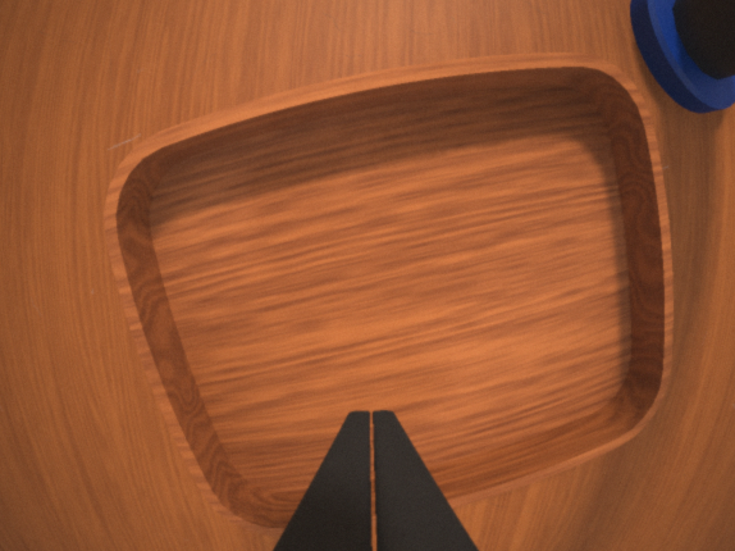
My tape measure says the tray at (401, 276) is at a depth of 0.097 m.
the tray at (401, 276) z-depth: 0.097 m
